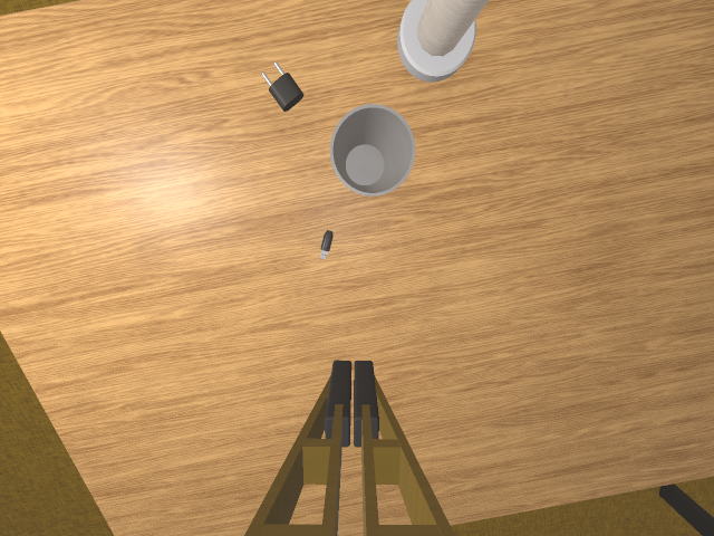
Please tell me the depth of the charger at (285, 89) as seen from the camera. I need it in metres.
around 0.325 m
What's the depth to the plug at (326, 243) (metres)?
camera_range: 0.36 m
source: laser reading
0.36 m
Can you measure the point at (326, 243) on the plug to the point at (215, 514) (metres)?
around 0.517 m
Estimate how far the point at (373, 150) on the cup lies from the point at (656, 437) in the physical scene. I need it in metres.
around 0.684 m
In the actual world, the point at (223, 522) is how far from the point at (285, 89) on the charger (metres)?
around 0.688 m
